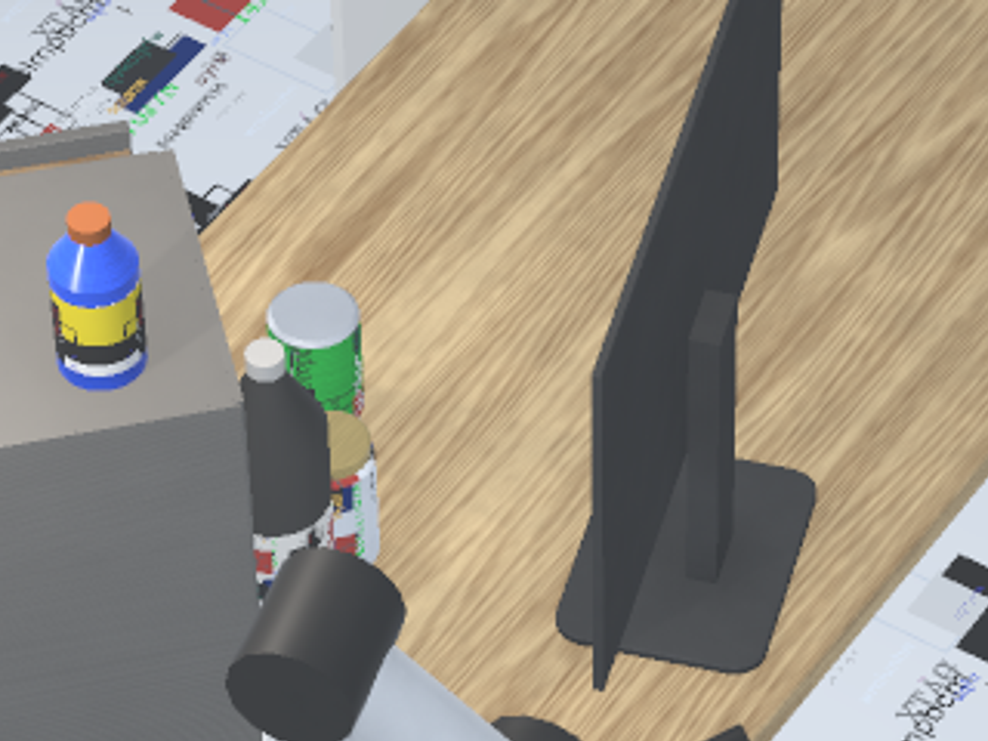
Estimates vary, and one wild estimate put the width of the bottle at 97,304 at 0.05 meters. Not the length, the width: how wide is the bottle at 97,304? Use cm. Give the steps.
Depth ≈ 406.4 cm
Edges: (50, 301), (139, 292)
Size in pixels = √((139 − 50)² + (301 − 292)²) = 89 px
Focal length ≈ 5900 px
Physical size = depth × size in pixels ÷ focal length = 406.4 × 89 ÷ 5900 = 6.1 cm
